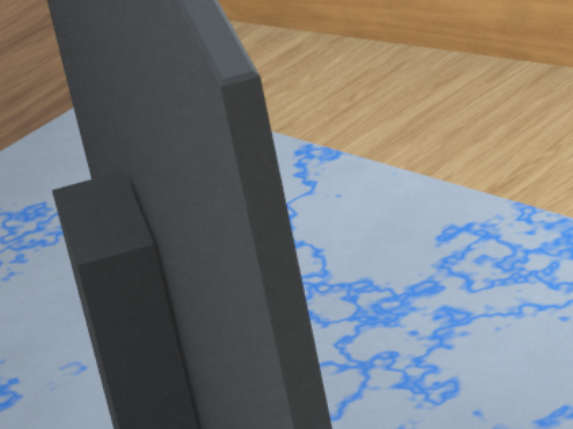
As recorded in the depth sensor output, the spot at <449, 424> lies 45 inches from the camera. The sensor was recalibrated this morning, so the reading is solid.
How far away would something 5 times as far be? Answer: 225 inches
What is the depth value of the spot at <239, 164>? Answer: 18.7 inches
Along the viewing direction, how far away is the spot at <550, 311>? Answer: 47.7 inches
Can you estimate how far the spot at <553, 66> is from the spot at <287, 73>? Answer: 14.3 inches
